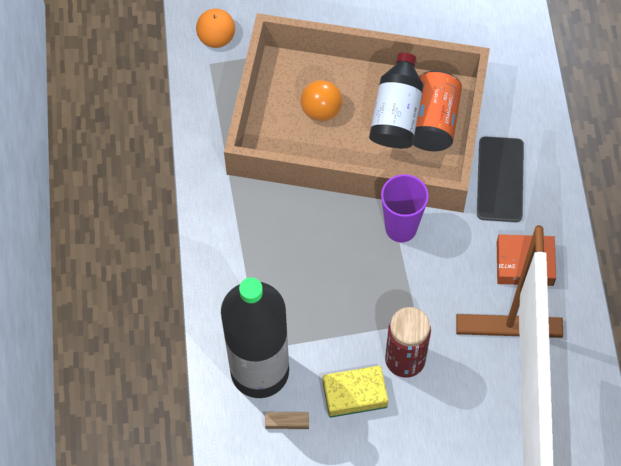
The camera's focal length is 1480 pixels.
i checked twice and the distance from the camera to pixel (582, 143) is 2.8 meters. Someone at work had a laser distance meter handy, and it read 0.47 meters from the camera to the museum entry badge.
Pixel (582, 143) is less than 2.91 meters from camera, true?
yes
